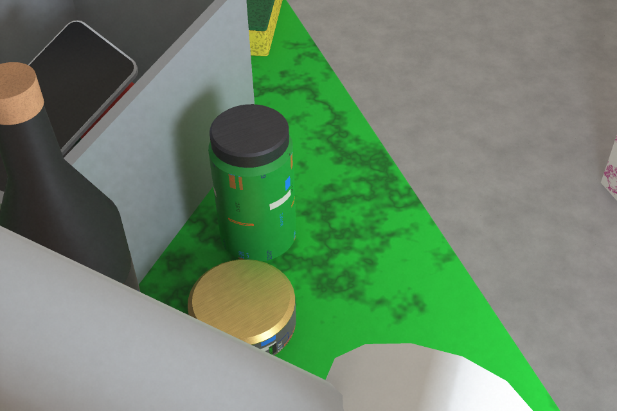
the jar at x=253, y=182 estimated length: 13.5 centimetres
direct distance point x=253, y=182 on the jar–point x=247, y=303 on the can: 9.5 centimetres
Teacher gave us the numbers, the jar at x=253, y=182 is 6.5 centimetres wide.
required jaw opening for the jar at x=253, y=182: 6.5 centimetres
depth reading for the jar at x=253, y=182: 65.4 centimetres
